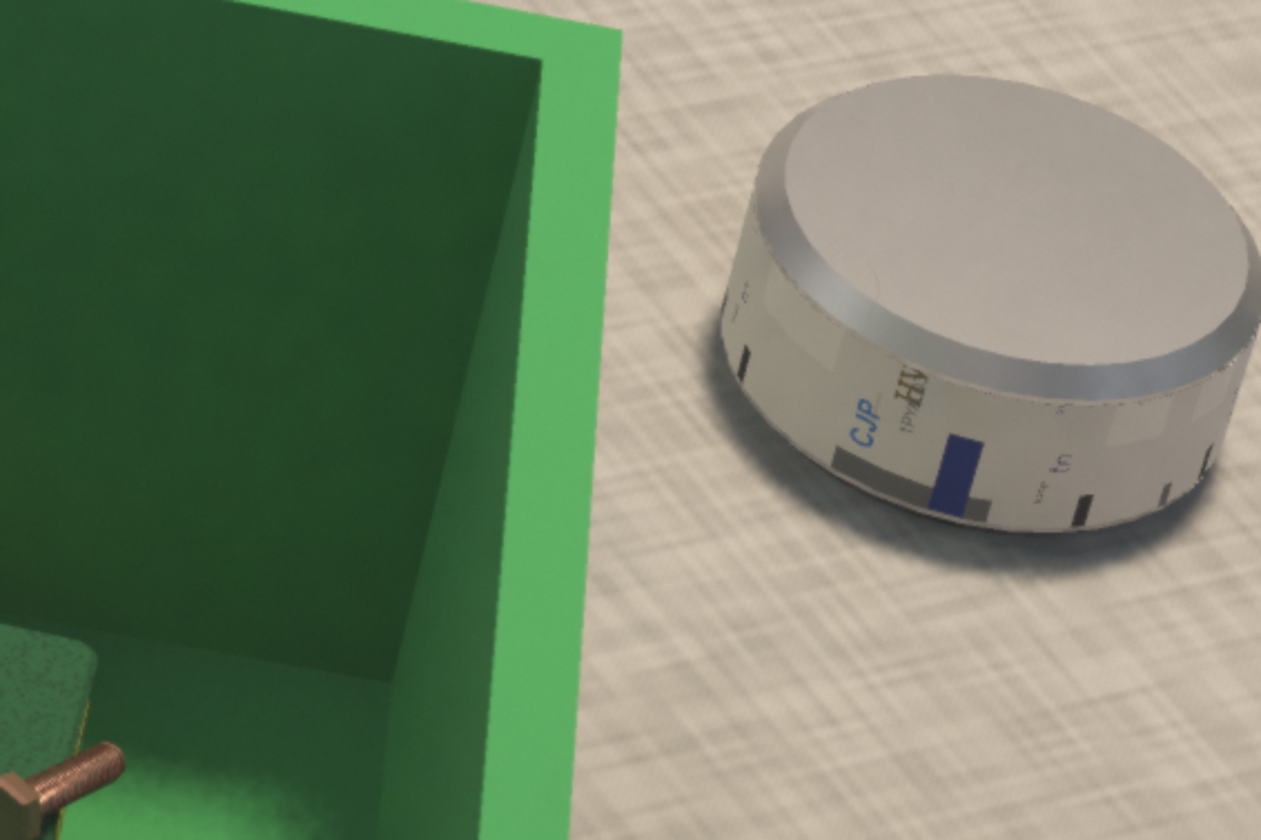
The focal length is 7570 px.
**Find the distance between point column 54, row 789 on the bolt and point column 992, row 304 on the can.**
Around 0.216 meters.

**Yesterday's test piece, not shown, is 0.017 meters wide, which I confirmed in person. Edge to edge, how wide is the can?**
About 0.084 meters across.

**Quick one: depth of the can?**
Depth: 1.201 meters.

